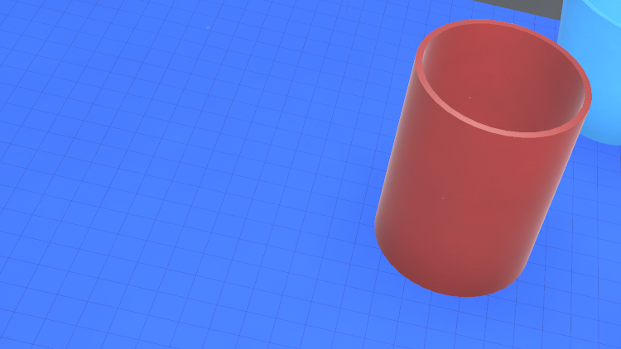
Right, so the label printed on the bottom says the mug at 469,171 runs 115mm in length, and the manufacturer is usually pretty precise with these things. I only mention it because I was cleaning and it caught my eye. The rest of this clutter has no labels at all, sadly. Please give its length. 115mm
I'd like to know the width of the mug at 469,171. 67mm
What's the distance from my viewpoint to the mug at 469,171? 401mm
